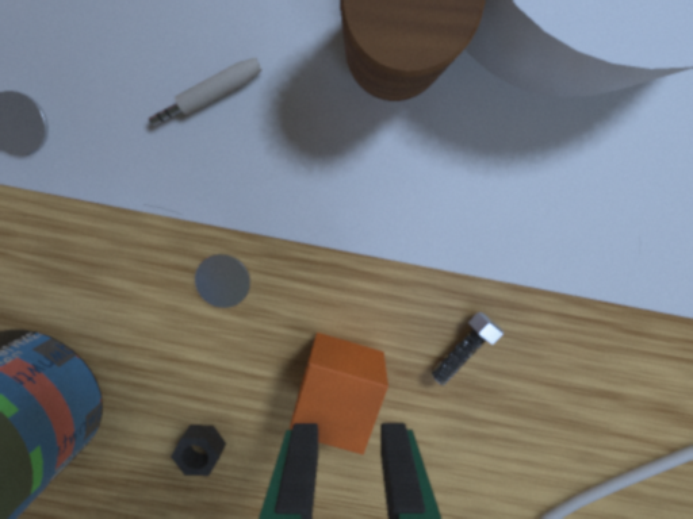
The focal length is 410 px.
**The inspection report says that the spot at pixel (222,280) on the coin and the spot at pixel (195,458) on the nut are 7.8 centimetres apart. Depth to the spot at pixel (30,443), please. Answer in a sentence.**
The depth of the spot at pixel (30,443) is 13 centimetres.

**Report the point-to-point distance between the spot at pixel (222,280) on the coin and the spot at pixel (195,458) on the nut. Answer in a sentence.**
Going straight from the spot at pixel (222,280) on the coin to the spot at pixel (195,458) on the nut covers 7.8 centimetres.

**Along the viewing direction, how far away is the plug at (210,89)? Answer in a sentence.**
The z-distance from the camera to the plug at (210,89) is 13.5 centimetres.

